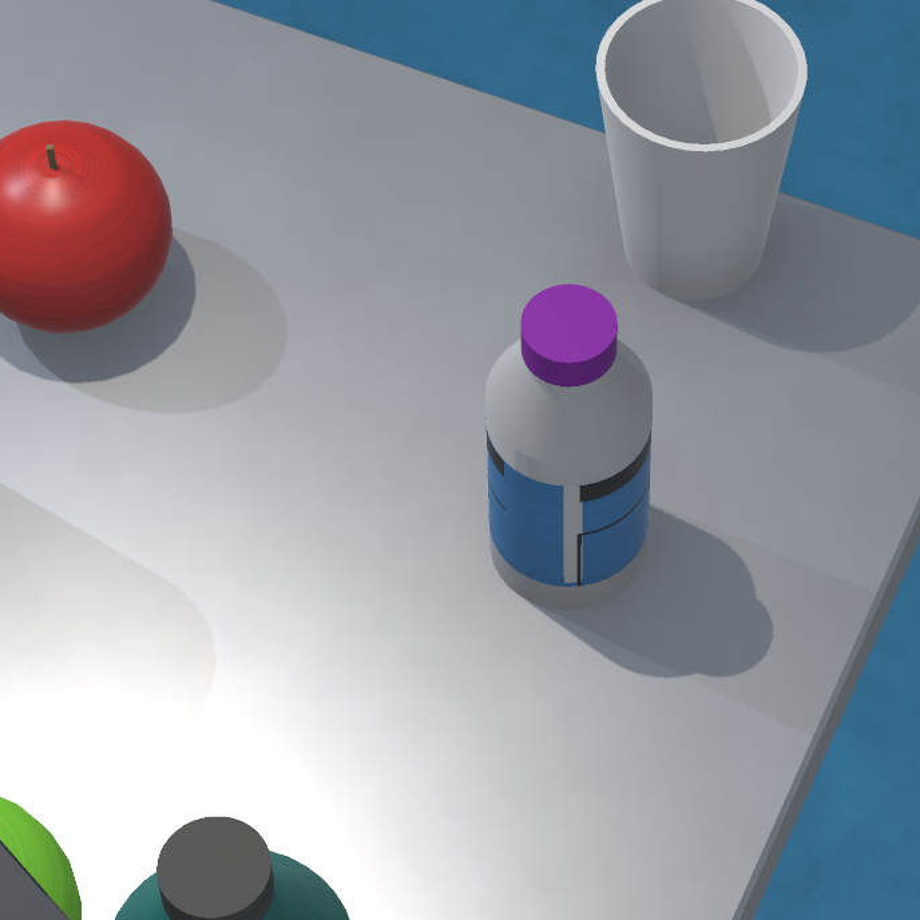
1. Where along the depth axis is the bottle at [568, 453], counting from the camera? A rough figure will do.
I'd estimate 46 inches.
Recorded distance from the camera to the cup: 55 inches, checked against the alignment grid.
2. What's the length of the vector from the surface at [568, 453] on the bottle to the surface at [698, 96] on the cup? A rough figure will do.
I get 8 inches.
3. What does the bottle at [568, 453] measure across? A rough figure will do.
2 inches wide.
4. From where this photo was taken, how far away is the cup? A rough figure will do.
Based on your figure, 55 inches.
